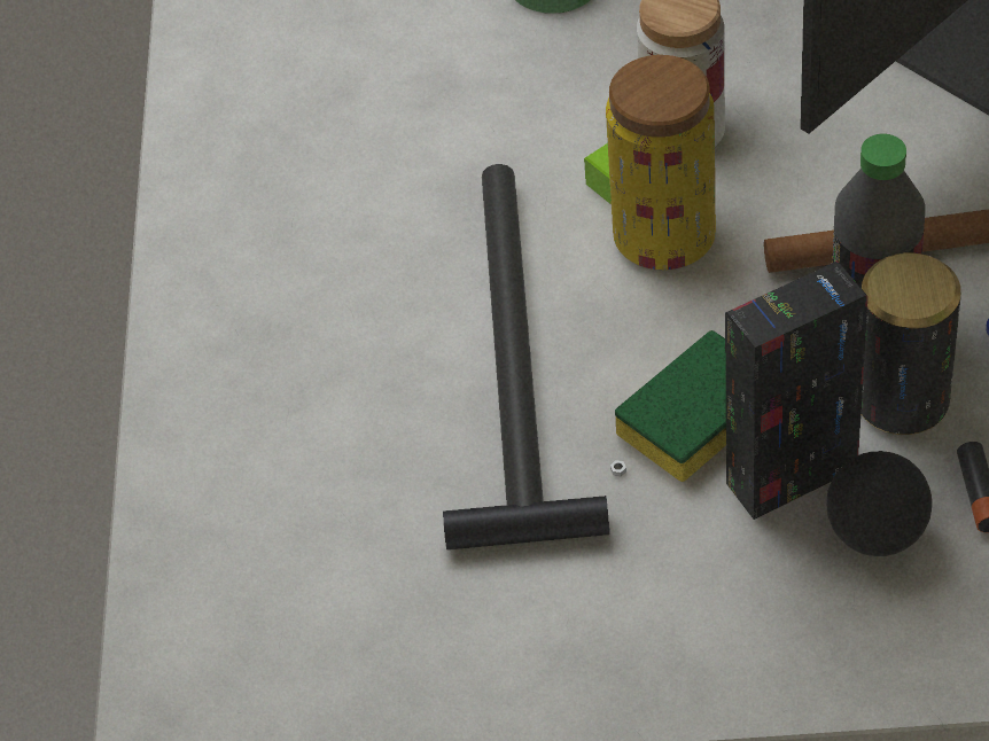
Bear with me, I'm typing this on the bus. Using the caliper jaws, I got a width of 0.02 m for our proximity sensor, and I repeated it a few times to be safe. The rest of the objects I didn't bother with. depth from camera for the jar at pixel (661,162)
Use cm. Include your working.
Actual size ≈ 7.3 cm
Edge pixels: (610, 162), (714, 161)
Size in pixels = √((714 - 610)² + (162 - 161)²) = 104 px
Focal length ≈ 2540 px
Distance from the camera = focal length × actual size / size in pixels = 2540 × 7.3 / 104 = 178.3 cm
